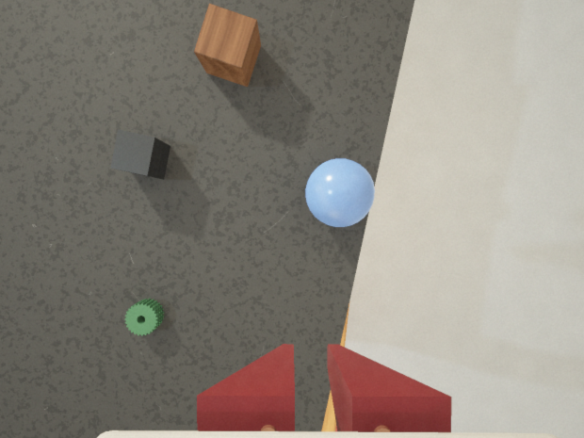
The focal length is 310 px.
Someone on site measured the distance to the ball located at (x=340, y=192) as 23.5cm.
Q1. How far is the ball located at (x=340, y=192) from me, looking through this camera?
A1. The camera is separated from the ball located at (x=340, y=192) by 23.5cm.

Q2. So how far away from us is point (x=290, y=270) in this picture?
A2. Measured from the camera, point (x=290, y=270) is 29.4cm away.

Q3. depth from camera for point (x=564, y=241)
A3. The depth of point (x=564, y=241) is 112.9cm.

